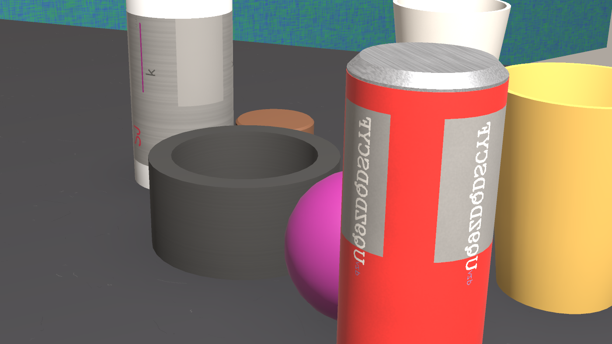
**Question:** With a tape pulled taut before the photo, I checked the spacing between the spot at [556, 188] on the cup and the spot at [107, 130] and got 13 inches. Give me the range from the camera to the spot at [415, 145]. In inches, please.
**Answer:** Around 9.5 inches.

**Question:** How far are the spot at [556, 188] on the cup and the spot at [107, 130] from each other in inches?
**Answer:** 13 inches.

